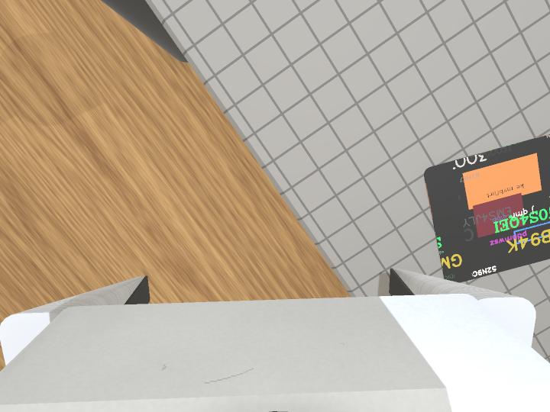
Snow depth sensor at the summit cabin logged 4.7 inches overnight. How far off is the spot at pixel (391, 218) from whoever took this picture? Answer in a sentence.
I'd say 6.4 inches.

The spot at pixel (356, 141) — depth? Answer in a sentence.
The spot at pixel (356, 141) sits about 6.1 inches away.

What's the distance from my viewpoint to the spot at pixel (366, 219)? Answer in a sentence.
I'd say 6.4 inches.

